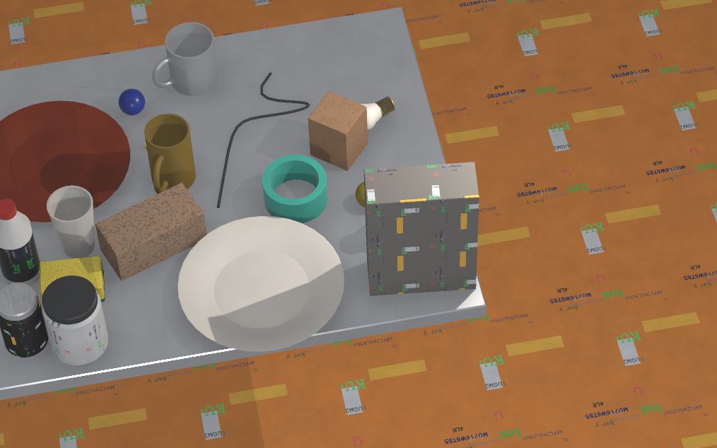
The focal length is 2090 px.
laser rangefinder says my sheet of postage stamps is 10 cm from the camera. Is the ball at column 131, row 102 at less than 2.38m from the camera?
Nope
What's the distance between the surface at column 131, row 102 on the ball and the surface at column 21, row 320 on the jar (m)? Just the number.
0.48
